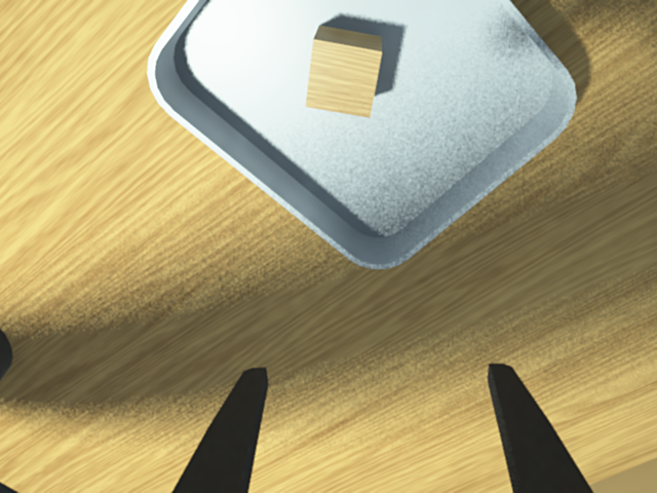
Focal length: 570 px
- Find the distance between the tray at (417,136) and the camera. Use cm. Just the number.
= 34.1
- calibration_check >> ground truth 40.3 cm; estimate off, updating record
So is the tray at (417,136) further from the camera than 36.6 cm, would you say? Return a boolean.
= True
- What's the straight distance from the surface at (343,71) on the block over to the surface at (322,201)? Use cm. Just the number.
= 12
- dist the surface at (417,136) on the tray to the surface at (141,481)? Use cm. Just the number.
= 49.6
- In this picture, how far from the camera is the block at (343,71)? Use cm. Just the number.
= 34.2
